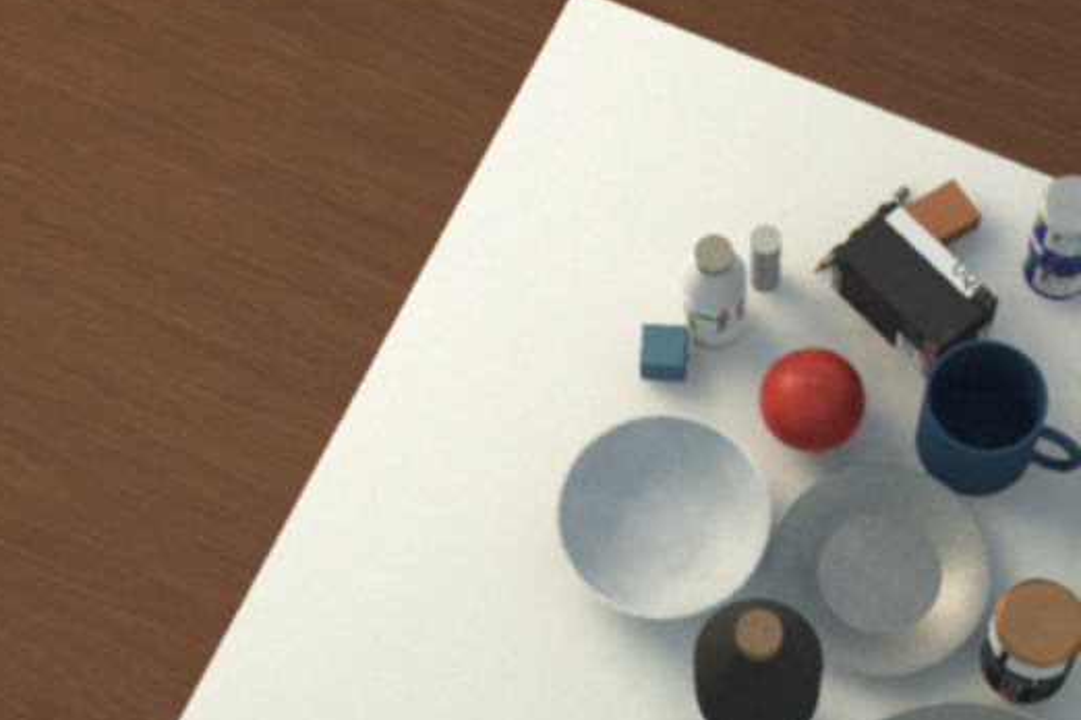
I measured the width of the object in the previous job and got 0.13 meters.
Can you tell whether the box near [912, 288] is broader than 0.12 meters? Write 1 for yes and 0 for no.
0

